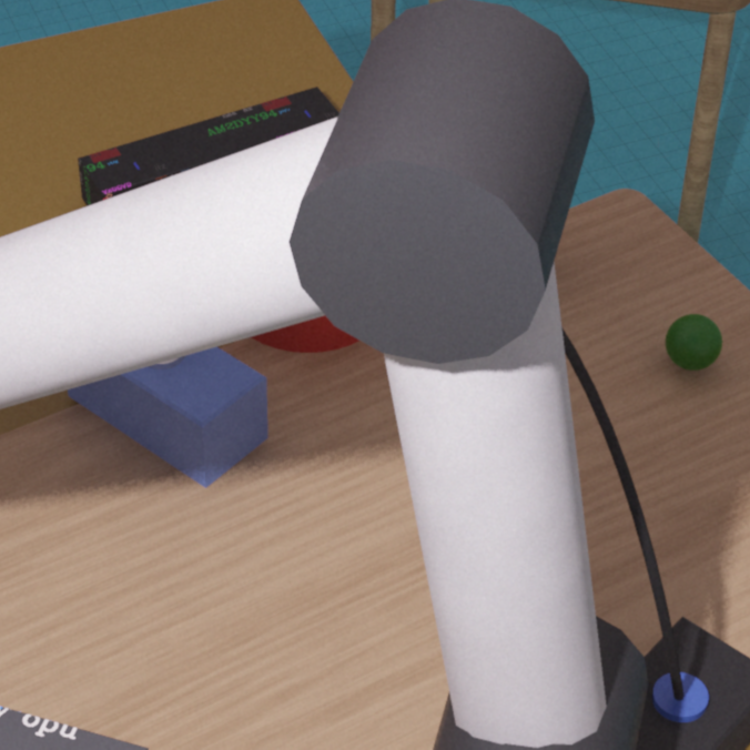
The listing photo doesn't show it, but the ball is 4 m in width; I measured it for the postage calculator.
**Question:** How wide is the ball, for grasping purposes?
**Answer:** It looks closer to 4 cm, so I'd double-check that 4 m.

